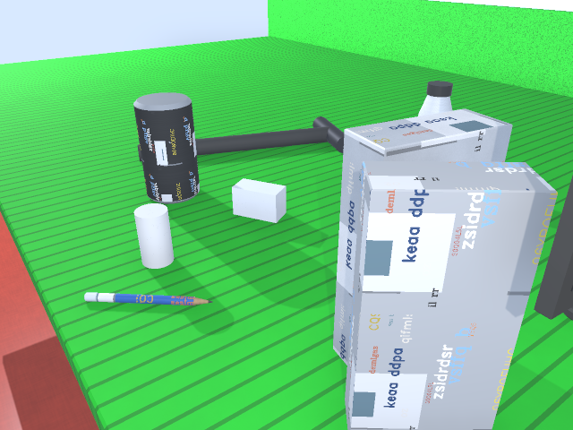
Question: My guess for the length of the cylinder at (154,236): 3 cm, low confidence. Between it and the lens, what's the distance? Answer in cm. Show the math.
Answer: True size ≈ 6.3 cm
Edge pixels: (149, 203), (158, 268)
Size in pixels = √((158 − 149)² + (268 − 203)²) = 66 px
Focal length ≈ 490 px
Distance from the camera = focal length × true size / size in pixels = 490 × 6.3 / 66 = 46.8 cm
